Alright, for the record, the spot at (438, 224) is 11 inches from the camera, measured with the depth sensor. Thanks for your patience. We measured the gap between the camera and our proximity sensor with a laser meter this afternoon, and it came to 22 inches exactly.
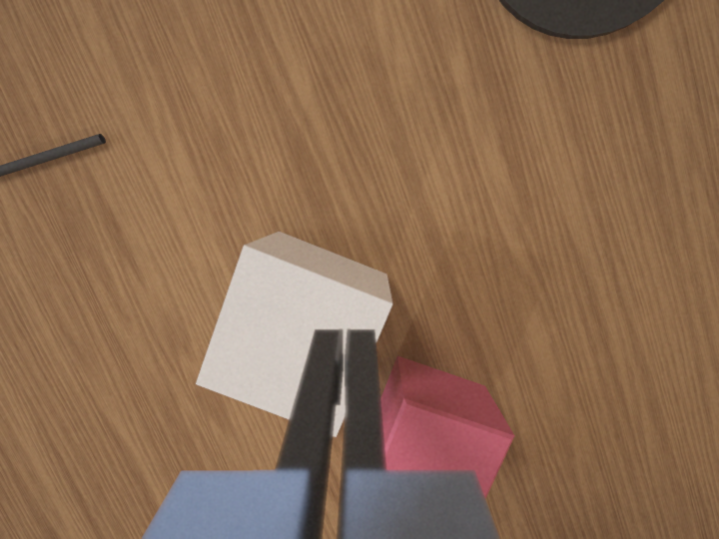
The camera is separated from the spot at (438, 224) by 11 inches.
